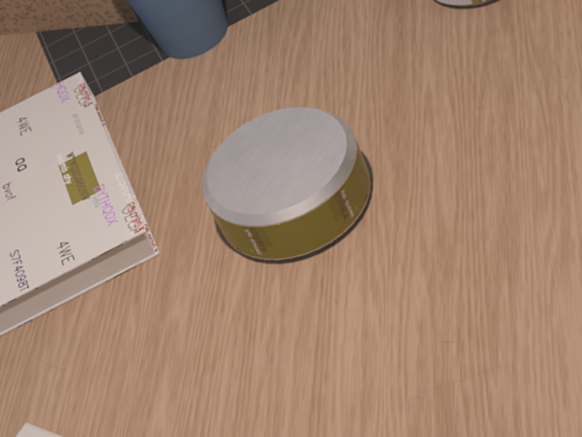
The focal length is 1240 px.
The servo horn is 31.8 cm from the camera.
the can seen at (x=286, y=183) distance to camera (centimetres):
62.7
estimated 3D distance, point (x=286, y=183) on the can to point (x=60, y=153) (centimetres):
17.1
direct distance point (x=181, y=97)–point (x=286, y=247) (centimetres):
17.5
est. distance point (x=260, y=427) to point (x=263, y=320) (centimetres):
6.3
